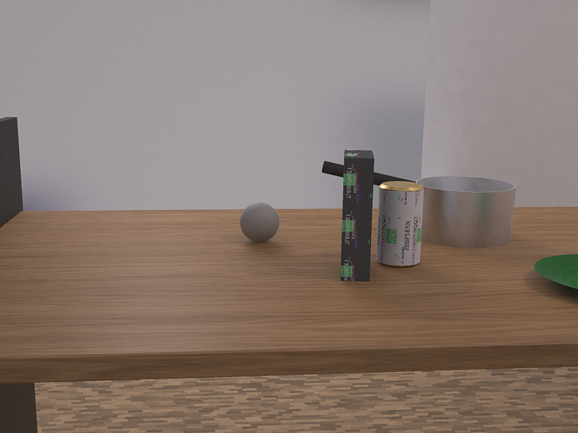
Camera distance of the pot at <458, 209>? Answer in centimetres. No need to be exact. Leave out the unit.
119

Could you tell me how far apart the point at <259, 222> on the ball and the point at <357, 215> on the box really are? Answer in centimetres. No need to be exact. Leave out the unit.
24

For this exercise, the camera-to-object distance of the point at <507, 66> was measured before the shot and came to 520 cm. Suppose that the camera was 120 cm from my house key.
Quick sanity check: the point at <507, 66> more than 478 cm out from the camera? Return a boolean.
True

